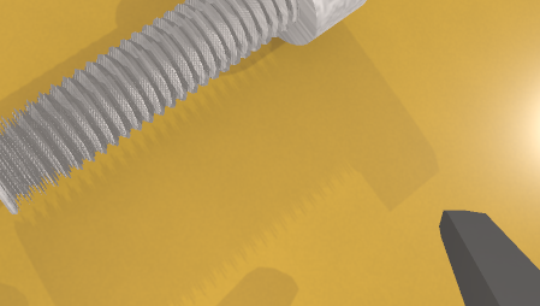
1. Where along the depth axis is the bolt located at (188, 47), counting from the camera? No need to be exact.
12 cm.
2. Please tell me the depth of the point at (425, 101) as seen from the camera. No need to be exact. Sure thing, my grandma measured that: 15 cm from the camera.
That's 15 cm.
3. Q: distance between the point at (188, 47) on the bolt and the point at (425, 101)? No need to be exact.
6 cm
